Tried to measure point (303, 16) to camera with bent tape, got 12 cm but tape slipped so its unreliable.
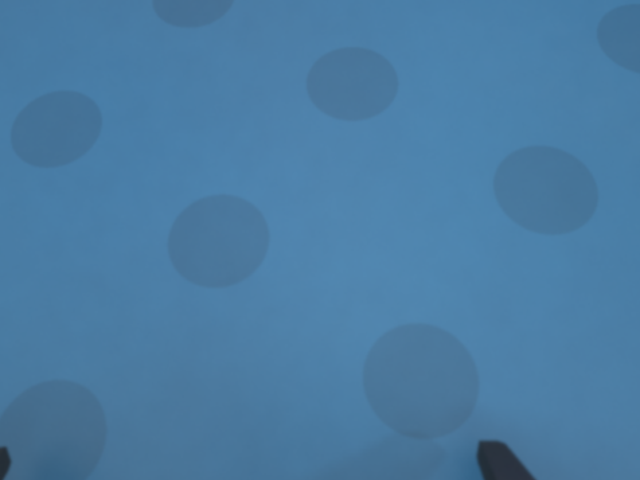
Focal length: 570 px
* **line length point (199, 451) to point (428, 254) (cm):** 5.9
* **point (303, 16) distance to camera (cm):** 14.5
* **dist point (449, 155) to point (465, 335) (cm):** 4.1
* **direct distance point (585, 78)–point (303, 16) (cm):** 6.9
